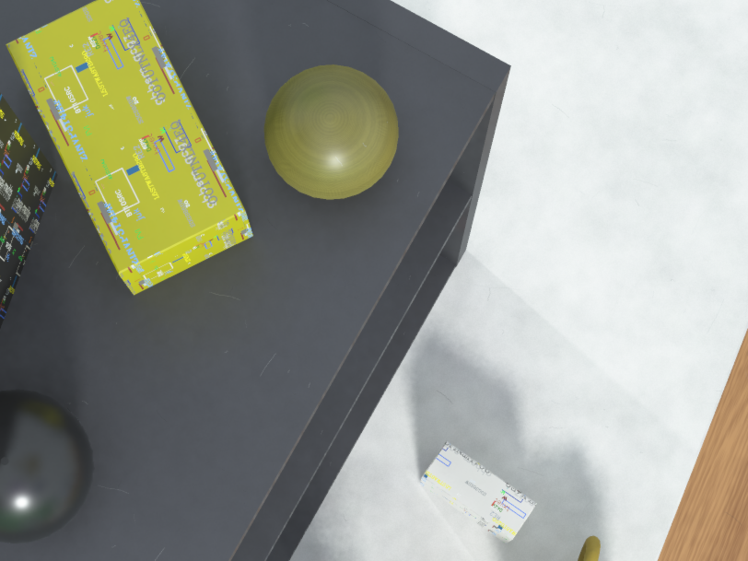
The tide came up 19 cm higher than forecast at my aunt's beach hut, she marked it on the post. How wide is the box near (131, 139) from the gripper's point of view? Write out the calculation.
Depth ≈ 111.3 cm
Edge pixels: (68, 170), (192, 108)
Apparent size = √((192 − 68)² + (170 − 108)²) = 139 px
Focal length ≈ 2340 px
Physical size = depth × apparent size ÷ focal length = 111.3 × 139 ÷ 2340 = 6.6 cm
